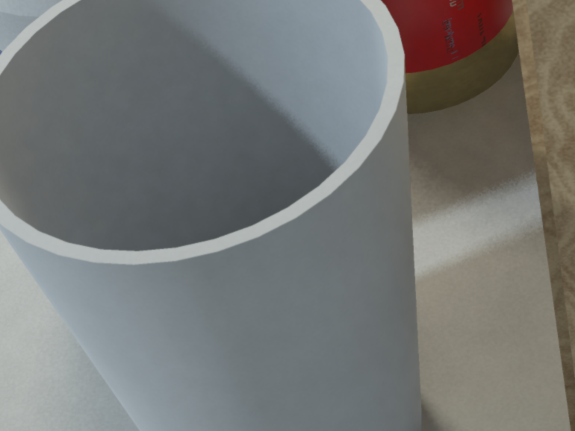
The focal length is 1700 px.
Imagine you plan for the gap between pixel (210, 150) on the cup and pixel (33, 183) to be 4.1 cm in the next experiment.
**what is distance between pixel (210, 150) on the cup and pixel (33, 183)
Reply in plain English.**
Straight line: 4.8 cm.

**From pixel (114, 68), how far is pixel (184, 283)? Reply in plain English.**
Estimated: 7.6 cm.

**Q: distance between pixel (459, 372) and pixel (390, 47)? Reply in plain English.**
Around 11.1 cm.

